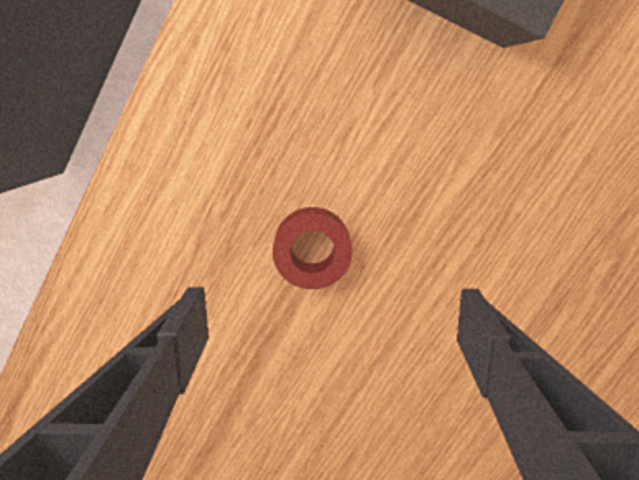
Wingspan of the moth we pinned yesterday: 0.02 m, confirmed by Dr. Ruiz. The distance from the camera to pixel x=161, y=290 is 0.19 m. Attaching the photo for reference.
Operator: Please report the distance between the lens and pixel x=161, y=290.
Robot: 0.19 m.
